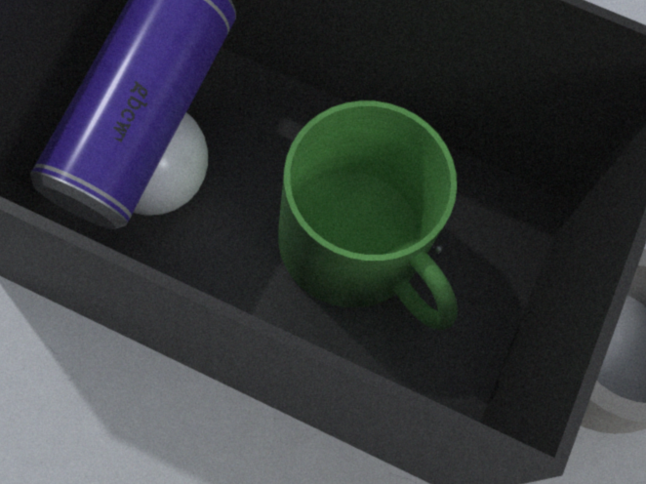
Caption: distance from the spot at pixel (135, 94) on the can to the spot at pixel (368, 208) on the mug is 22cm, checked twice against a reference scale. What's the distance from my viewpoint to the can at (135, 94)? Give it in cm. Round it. 55cm from the camera.
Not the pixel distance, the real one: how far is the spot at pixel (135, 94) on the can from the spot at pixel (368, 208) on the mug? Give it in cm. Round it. I get 22cm.
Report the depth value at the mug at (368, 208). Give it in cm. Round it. The camera is 69cm from the mug at (368, 208).
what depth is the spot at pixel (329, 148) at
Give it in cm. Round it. 65cm from the camera.
